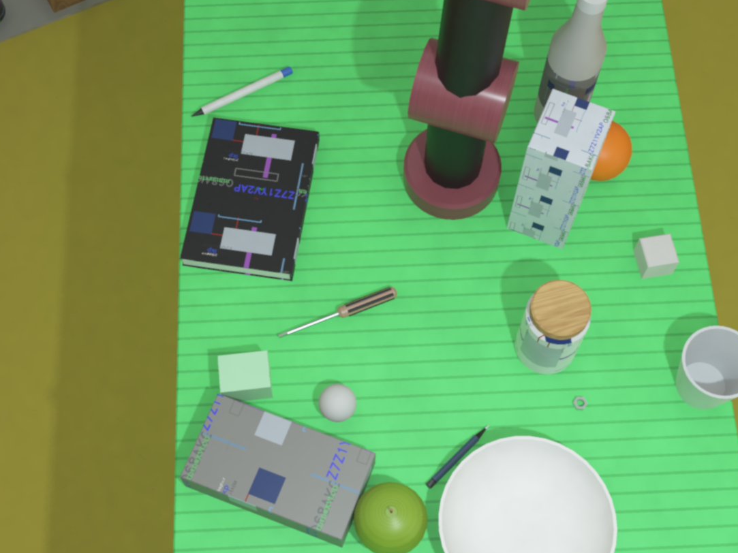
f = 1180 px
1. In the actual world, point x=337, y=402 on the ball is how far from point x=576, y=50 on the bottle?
They're about 44.4 cm apart.
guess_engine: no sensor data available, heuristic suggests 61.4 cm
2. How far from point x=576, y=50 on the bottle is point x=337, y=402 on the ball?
Roughly 44.4 cm.
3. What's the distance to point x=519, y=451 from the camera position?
119.8 cm.
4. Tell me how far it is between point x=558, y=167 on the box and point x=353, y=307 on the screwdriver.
Just about 27.1 cm.
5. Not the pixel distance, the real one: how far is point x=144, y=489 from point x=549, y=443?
94.6 cm or so.
